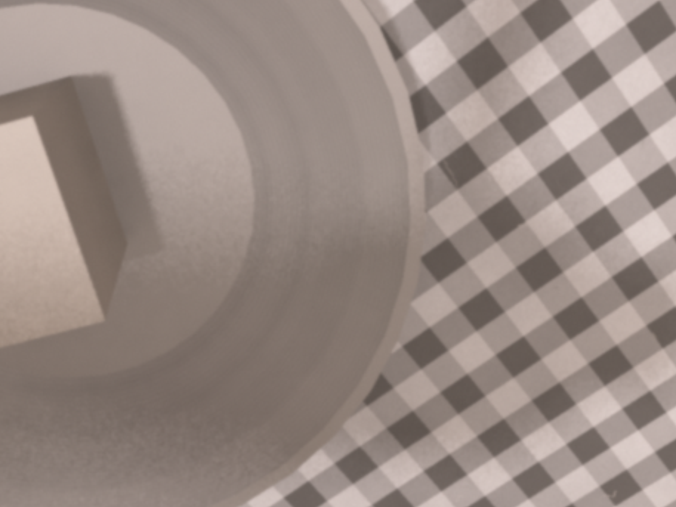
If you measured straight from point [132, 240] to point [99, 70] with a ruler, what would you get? 38 mm
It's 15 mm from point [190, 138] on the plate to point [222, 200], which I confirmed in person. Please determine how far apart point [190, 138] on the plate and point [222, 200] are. 15 mm
